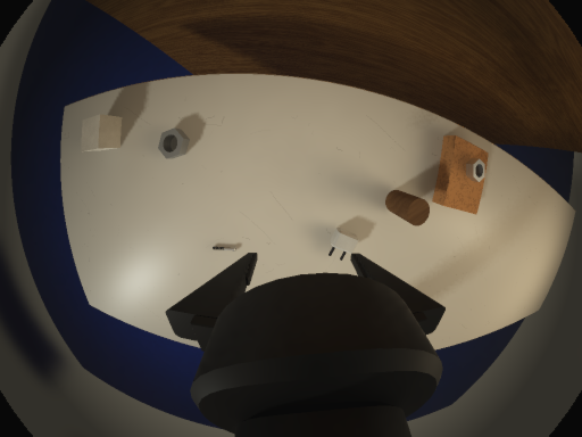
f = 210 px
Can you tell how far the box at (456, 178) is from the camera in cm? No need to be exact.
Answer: Approx. 24 cm.
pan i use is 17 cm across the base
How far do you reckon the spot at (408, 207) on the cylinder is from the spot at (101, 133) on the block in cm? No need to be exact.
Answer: Approx. 44 cm.
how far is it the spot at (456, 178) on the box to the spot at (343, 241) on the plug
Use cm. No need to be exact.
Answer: Approx. 20 cm.
